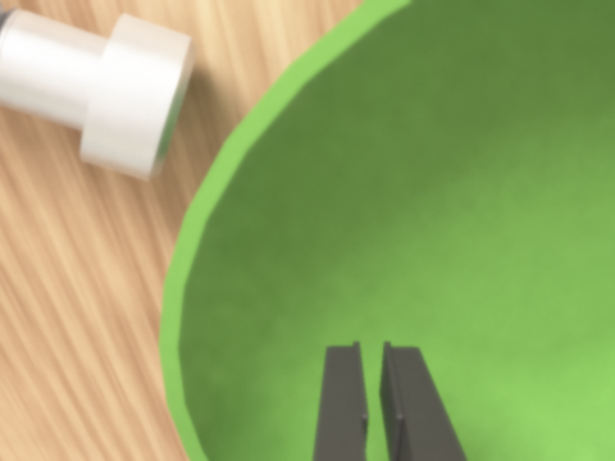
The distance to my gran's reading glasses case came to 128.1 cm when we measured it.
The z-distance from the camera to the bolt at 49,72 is 10.3 cm.
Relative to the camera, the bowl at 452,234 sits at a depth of 14 cm.
